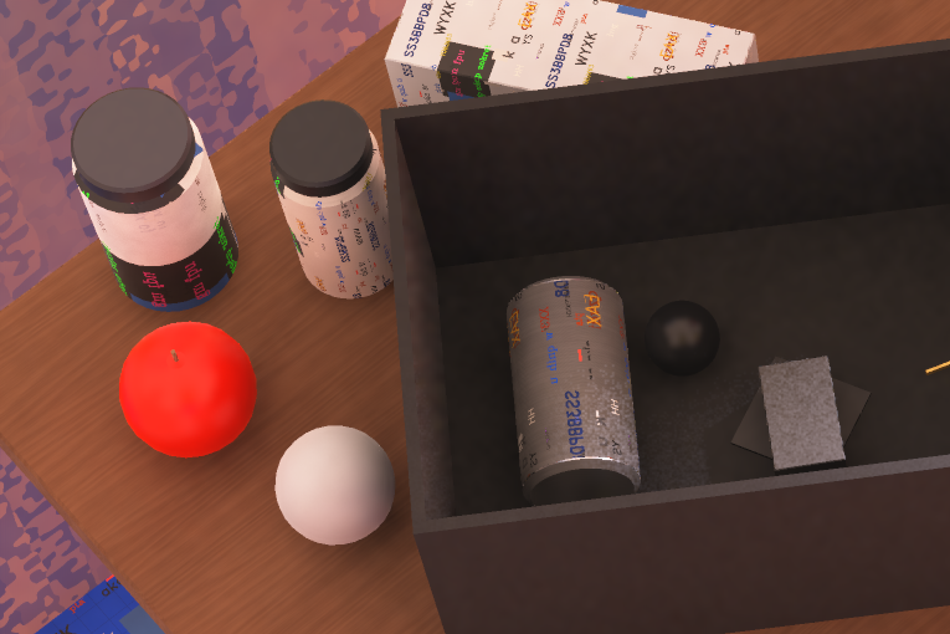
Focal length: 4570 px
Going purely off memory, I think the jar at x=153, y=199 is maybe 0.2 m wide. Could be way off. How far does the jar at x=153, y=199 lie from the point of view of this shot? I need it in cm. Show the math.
Real size ~ 7.2 cm
Endpoints: (94, 223), (214, 175)
Size in pixels = sqrt((214 - 94)**2 + (223 - 175)**2) = 129 px
Depth = focal length * real size / size in pixels = 4570 * 7.2 / 129 = 255.1 cm
